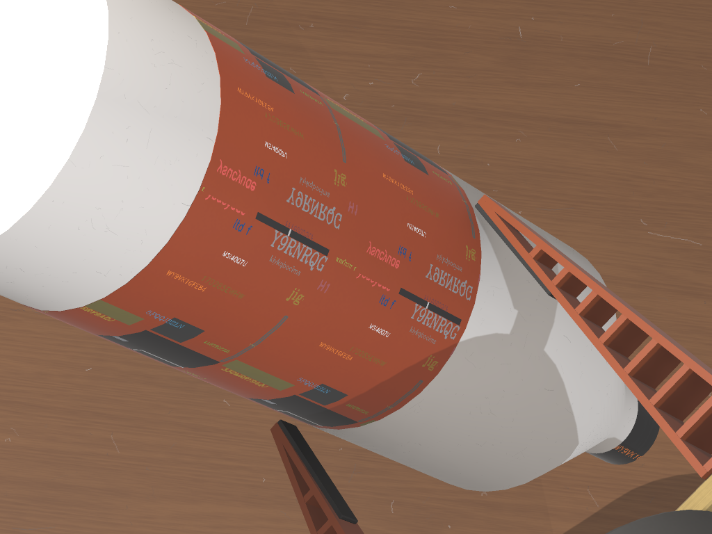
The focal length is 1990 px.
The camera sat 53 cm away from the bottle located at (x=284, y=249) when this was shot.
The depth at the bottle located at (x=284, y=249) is 53 cm.
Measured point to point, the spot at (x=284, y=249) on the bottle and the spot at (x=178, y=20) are 6.7 cm apart.
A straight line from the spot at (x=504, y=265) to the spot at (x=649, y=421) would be 14.4 cm long.
